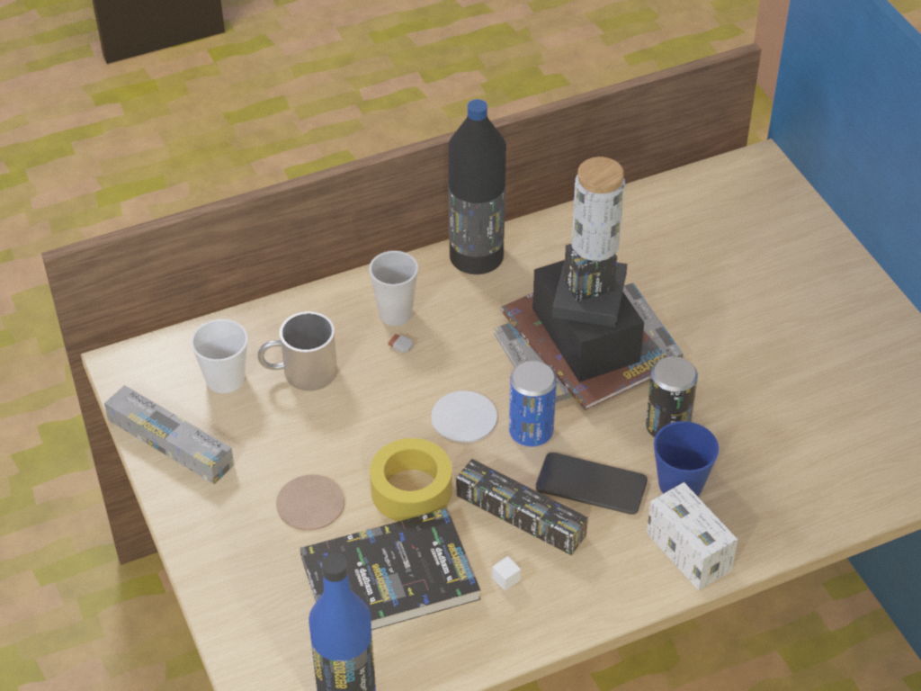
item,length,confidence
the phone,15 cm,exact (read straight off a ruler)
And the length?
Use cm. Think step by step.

Actual size ≈ 15.0 cm, as given
So the length is 15.0 cm.
